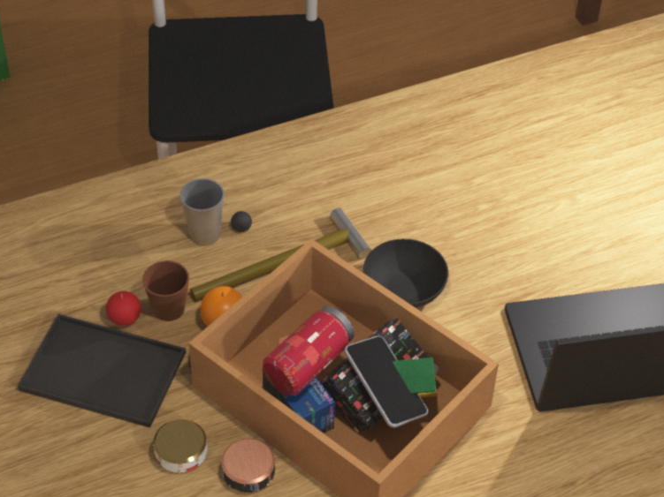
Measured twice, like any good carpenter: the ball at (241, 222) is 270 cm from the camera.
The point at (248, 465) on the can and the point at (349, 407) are 19 cm apart.
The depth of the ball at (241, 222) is 270 cm.
